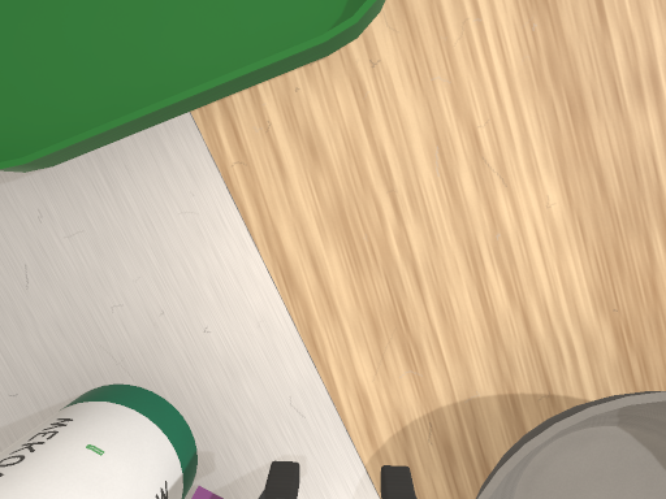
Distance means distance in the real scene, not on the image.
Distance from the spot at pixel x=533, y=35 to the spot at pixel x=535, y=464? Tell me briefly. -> About 165 mm, straight-line.
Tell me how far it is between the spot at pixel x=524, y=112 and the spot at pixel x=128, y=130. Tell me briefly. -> Approximately 148 mm.
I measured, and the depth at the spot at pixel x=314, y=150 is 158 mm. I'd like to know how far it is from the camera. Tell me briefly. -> Using the given value, 158 mm.
